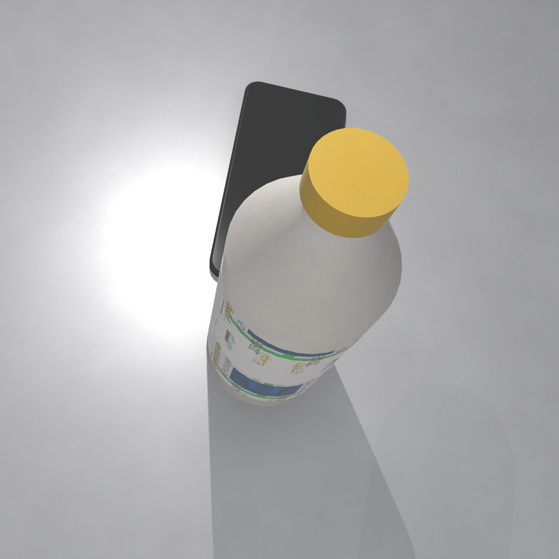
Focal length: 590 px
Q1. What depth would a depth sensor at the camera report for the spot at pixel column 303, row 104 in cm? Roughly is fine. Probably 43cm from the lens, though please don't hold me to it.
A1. Around 40cm.

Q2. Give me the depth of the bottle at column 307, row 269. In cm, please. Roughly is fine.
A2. The camera is 19cm from the bottle at column 307, row 269.

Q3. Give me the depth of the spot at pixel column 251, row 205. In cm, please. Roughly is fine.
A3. It's roughly 22cm from the lens.

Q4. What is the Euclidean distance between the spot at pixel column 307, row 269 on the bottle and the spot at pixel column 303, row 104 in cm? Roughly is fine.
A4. About 24cm apart.

